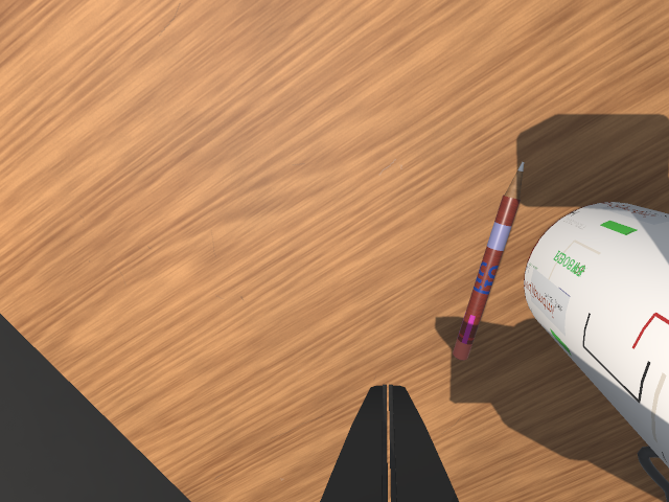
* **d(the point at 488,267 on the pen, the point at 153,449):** 22.2 cm
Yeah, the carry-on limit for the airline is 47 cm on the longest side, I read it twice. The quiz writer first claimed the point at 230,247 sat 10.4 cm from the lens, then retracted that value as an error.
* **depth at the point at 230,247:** 19.3 cm
